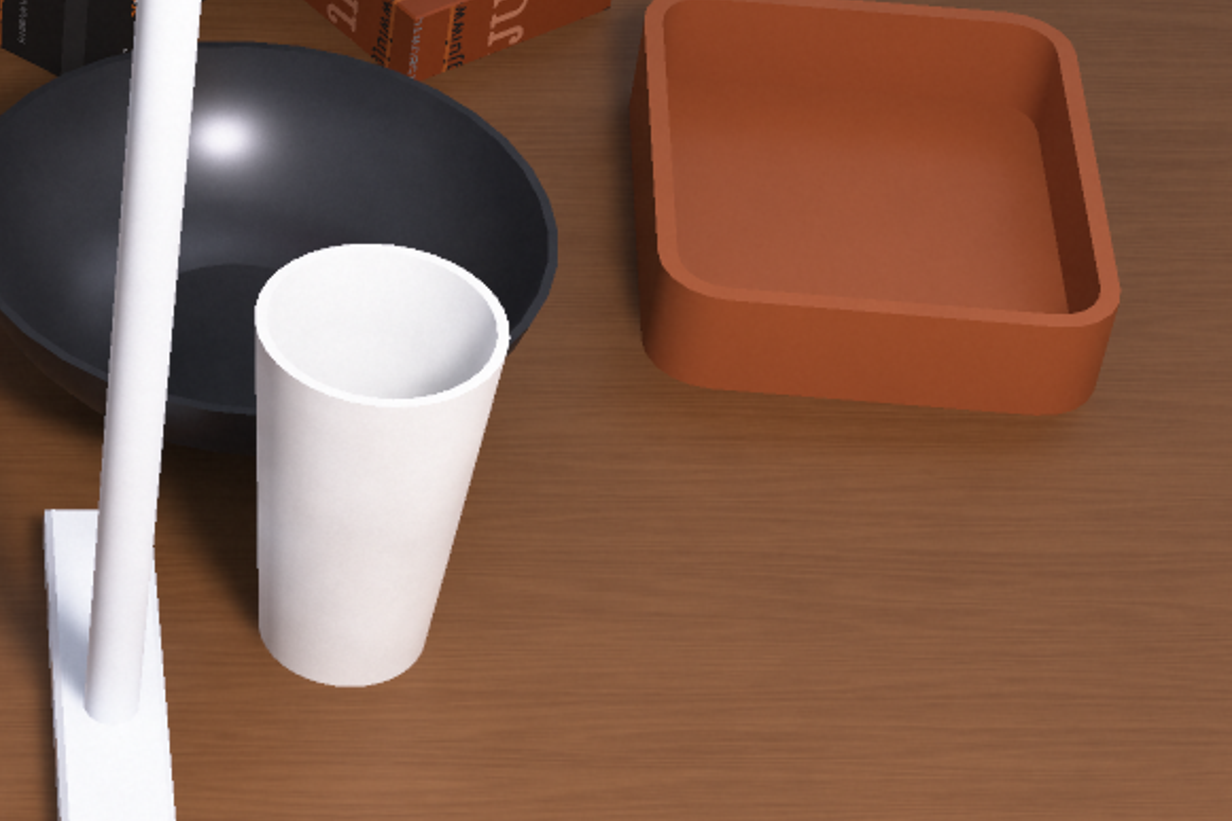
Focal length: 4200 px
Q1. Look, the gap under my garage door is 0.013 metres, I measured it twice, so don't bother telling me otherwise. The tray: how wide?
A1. About 0.14 metres.

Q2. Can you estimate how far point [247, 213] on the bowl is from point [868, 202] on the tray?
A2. About 0.2 metres.

